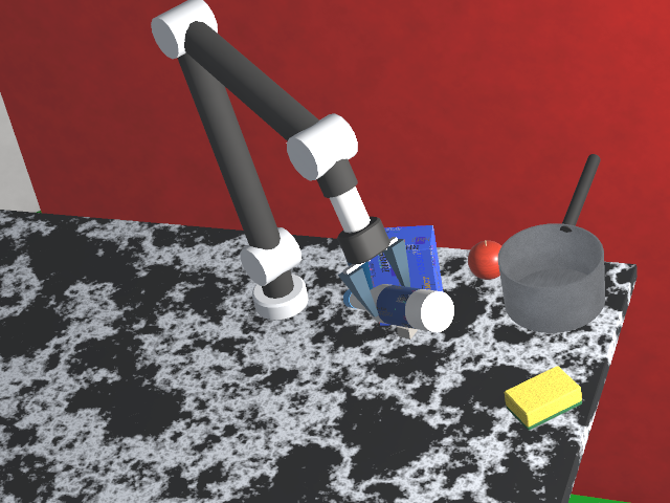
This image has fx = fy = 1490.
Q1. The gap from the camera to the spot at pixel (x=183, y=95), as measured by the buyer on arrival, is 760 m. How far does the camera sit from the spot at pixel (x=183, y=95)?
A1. About 3.06 m, going by the photo. Is 760 m a typo?

